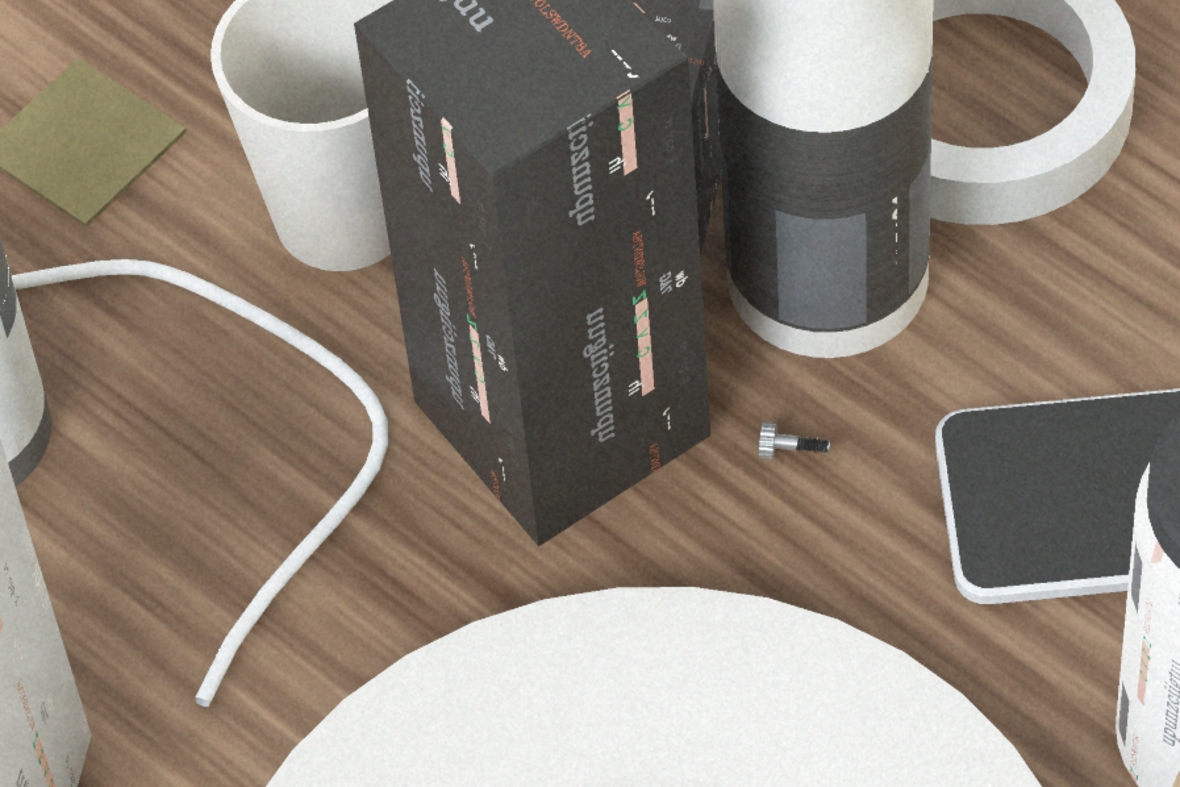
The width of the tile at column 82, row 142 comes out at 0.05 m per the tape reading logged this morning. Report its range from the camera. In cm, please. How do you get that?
Actual size = 5.0 cm, as given
Edge pixels: (30, 190), (132, 93)
Apparent size = sqrt((132 - 30)**2 + (190 - 93)**2) = 141 px
Focal length ~ 4360 px
Distance from the camera = focal length * actual size / apparent size = 4360 * 5.0 / 141 = 154.6 cm
